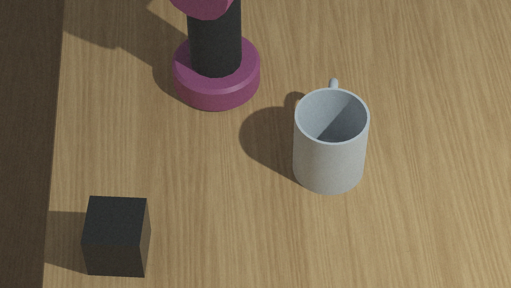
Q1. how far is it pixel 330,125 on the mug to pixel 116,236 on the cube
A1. Roughly 26.4 centimetres.

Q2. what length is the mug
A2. It's about 11.9 centimetres long.

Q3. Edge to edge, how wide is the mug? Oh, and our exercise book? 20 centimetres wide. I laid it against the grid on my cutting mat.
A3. My estimate is 7.3 centimetres.

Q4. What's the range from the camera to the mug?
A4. 107.9 centimetres or so.

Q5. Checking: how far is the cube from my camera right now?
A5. The cube sits about 95.7 centimetres away.

